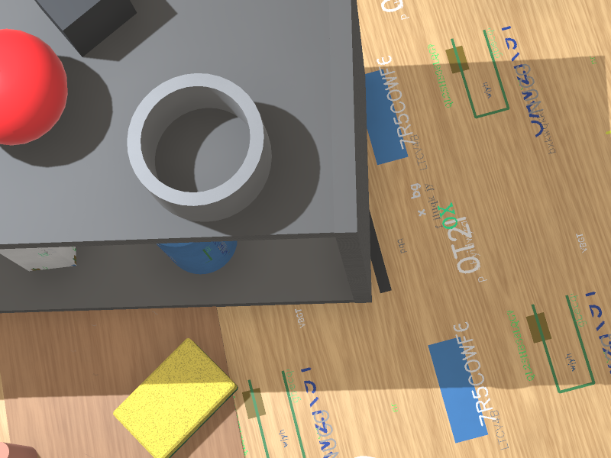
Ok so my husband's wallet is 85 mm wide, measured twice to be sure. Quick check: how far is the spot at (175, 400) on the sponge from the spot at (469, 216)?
~328 mm
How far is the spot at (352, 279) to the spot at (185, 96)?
~258 mm
